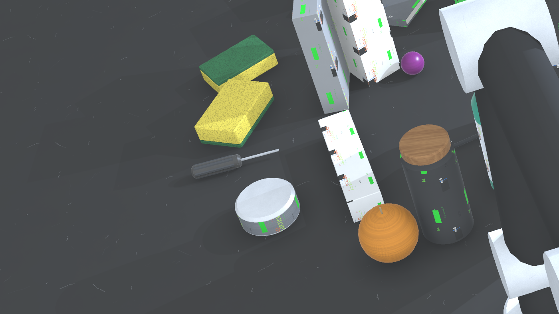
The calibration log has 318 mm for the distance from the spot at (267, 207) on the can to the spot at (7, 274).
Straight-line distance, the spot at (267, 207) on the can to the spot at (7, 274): 318 mm.
